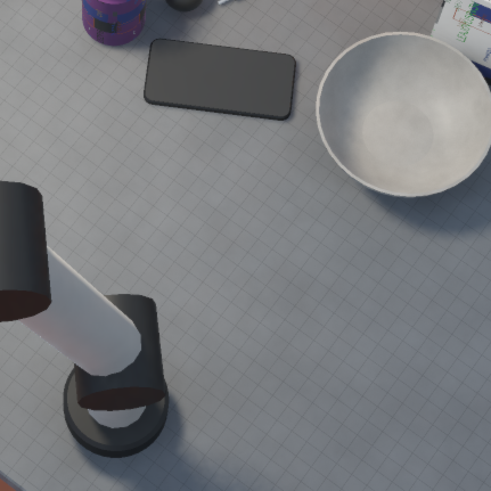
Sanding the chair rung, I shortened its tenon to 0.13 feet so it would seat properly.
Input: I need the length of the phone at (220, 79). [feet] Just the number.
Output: 0.5
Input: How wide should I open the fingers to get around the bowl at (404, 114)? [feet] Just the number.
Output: 0.6
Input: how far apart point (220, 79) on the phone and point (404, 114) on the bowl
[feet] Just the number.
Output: 0.6
